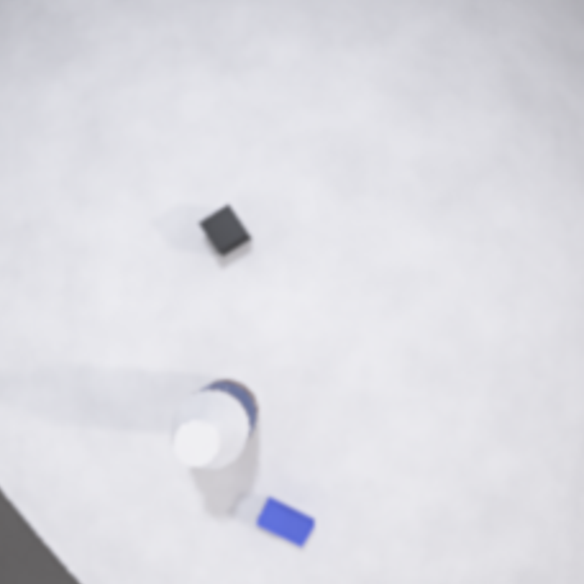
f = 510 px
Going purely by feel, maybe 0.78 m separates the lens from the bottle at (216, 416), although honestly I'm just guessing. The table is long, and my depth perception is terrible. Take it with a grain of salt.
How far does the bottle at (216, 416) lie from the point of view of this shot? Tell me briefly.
I'd say 0.348 m.
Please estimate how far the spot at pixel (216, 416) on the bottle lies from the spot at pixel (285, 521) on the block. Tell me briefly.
That's roughly 0.164 m.
